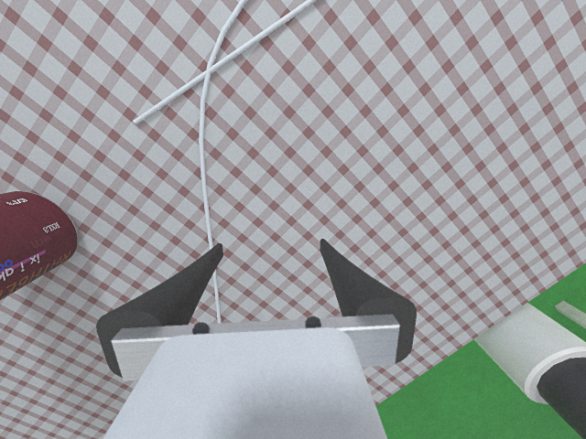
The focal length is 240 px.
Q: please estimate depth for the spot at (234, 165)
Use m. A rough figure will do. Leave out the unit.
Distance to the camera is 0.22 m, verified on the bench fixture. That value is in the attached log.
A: 0.22
